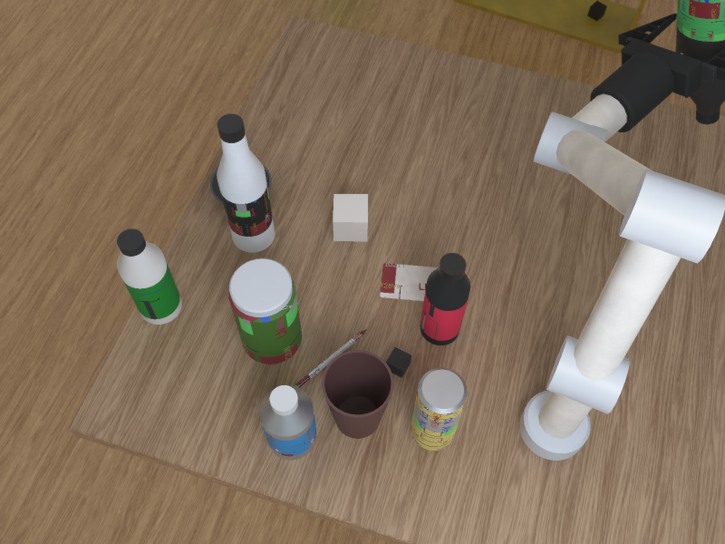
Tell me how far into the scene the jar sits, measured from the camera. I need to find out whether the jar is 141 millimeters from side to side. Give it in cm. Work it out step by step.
Actual span ≈ 7.4 cm
Endpoints: (234, 316), (297, 306)
Span in pixels = sqrt((297 - 234)^2 + (316 - 306)^2) = 64 px
Focal length ≈ 770 px
Distance = focal length * actual span / span in pixels = 770 * 7.4 / 64 = 89.0 cm
